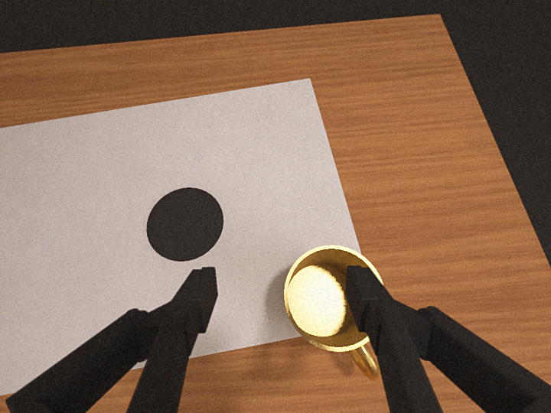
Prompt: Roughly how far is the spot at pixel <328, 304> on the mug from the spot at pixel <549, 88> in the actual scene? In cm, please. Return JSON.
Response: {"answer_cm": 156}

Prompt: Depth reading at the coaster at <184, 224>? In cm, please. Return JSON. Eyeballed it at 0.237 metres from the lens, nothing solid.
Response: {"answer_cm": 35.2}

